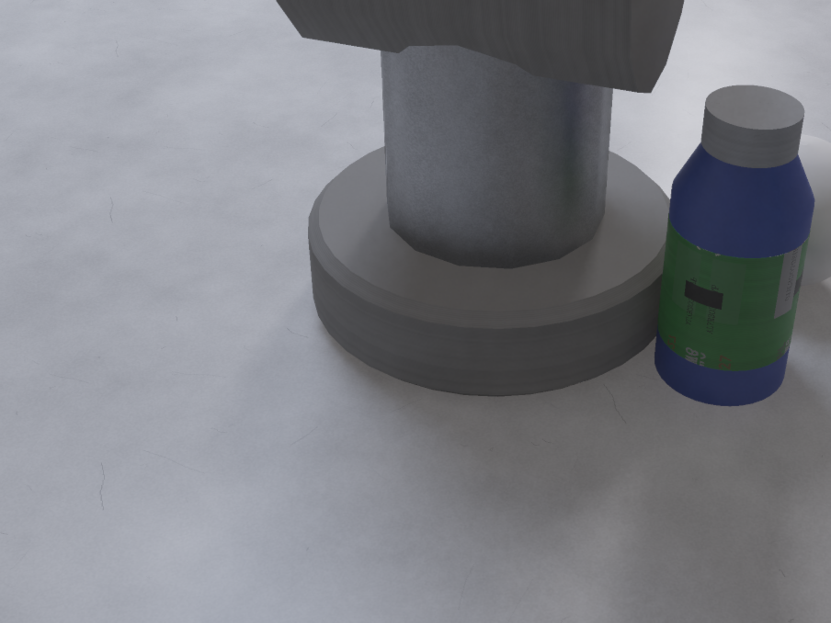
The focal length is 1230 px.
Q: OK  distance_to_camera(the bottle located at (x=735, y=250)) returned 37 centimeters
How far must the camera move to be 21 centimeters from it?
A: 16 centimeters
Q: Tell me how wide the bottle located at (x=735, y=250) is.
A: 4.3 centimeters
